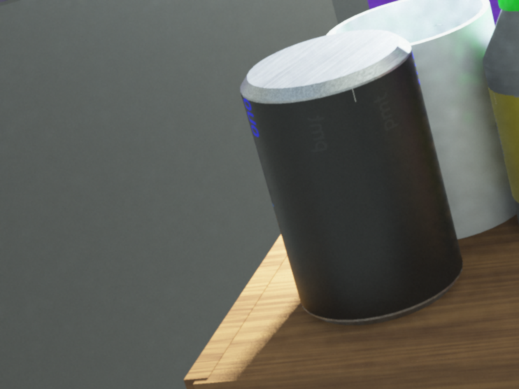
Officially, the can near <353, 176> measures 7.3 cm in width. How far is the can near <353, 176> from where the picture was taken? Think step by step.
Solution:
Real size ~ 7.3 cm (your figure)
Edges: (271, 199), (437, 158)
Apparent size = sqrt((437 - 271)**2 + (199 - 158)**2) = 171 px
Focal length ~ 1560 px
Depth = focal length * real size / apparent size = 1560 * 7.3 / 171 = 66.6 cm
